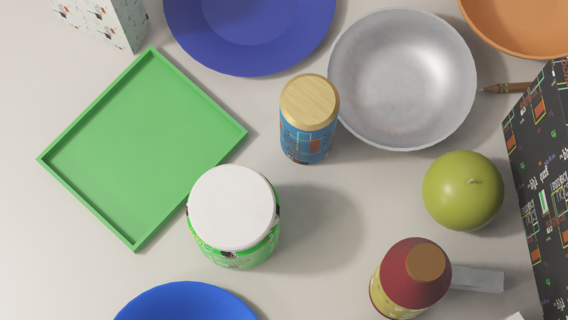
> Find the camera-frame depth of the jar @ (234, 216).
86.1 cm.
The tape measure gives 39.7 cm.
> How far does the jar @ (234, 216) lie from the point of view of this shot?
39.7 cm.
